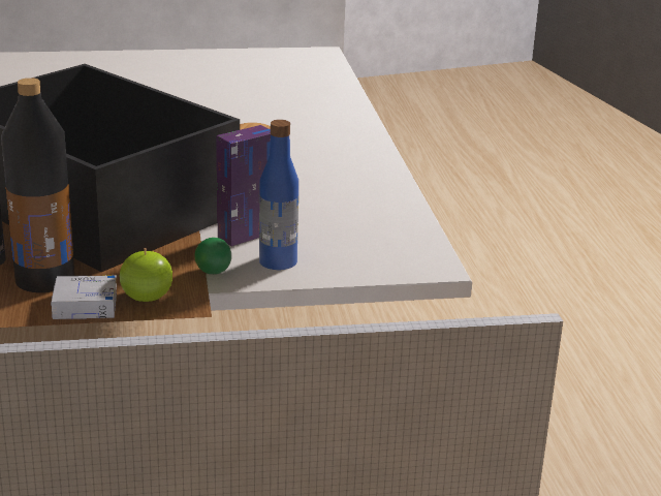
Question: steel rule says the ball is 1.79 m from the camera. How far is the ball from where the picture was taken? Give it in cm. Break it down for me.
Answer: Depth = 179.0 cm, as given
No estimate is needed, so the answer is 179.0 cm.
